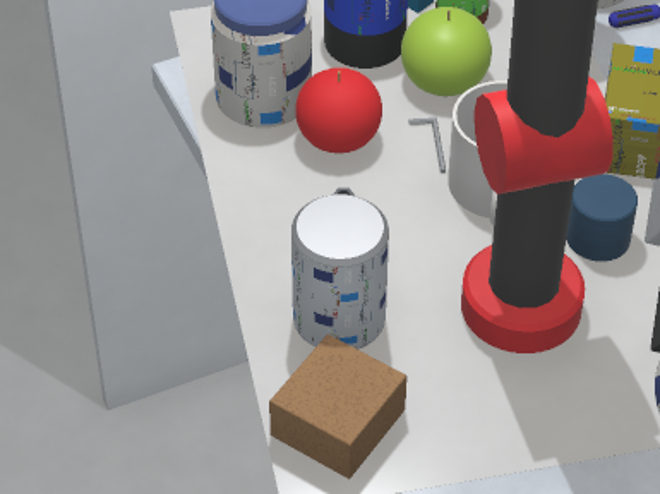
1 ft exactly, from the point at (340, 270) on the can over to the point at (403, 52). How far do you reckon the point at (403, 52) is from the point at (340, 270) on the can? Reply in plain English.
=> I get 1 ft.
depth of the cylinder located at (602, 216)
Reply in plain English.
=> 4.6 ft.
